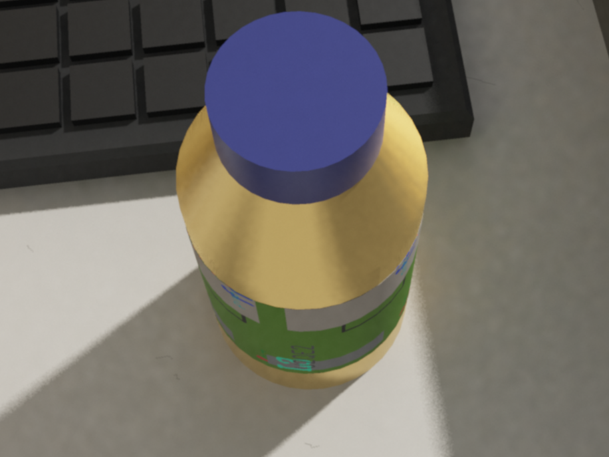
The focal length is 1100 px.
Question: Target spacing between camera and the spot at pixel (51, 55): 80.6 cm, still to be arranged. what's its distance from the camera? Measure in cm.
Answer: 28.5 cm.

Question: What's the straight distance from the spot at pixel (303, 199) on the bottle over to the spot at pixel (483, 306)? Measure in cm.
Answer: 10.2 cm.

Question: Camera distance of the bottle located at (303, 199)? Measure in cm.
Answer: 18.5 cm.

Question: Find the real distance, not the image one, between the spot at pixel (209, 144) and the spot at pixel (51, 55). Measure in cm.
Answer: 10.6 cm.

